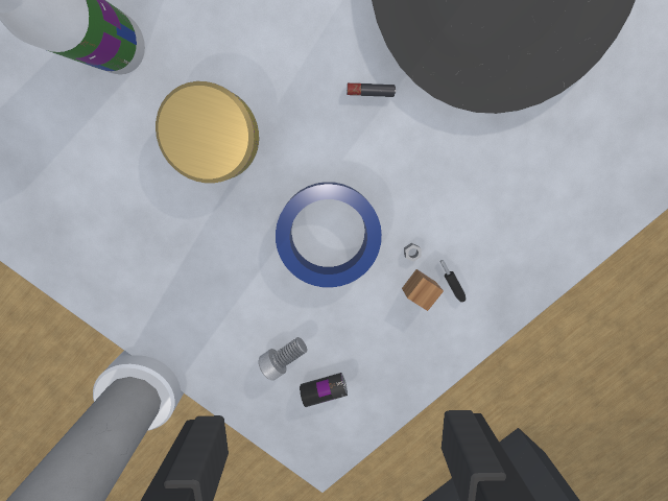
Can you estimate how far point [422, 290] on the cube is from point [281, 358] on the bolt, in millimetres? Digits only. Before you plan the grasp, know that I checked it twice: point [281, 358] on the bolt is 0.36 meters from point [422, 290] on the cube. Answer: 360
